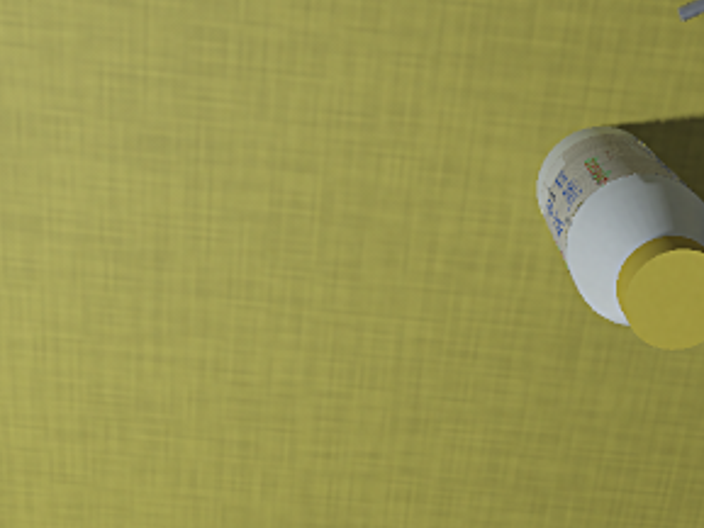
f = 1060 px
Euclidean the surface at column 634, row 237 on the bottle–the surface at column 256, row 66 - 16.6 cm
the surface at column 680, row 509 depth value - 45.9 cm
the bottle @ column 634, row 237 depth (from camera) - 30.9 cm
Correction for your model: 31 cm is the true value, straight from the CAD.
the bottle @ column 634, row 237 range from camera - 31 cm
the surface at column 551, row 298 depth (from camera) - 43.2 cm
